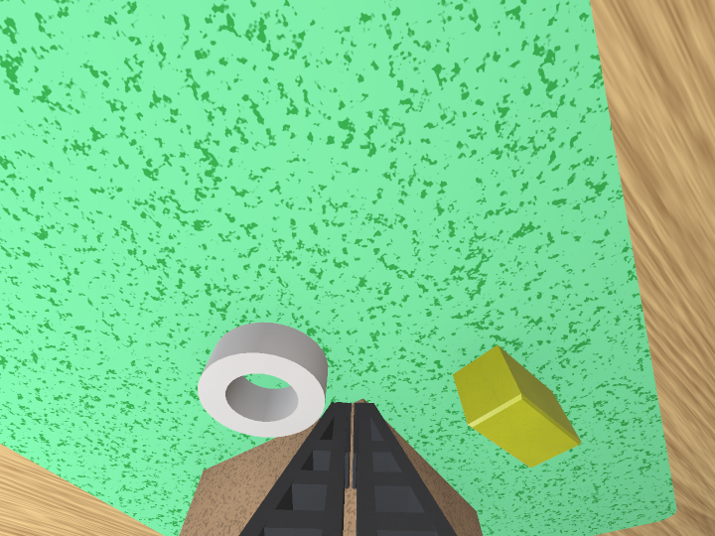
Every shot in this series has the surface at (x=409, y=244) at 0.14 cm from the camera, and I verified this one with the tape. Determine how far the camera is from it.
Roughly 0.139 metres. The 0.14 cm figure must have the wrong number or unit.

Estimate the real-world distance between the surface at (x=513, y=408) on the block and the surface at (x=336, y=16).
0.152 metres

